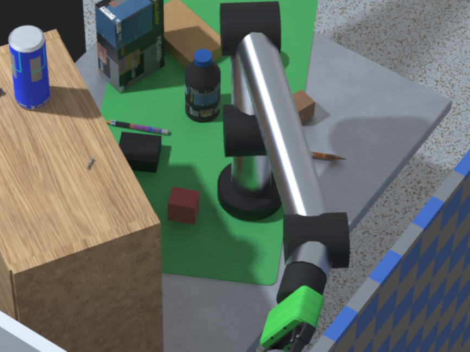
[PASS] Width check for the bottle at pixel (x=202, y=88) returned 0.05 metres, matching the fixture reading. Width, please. 0.05 metres wide.
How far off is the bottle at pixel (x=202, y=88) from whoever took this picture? The camera is 2.68 metres from the bottle at pixel (x=202, y=88).
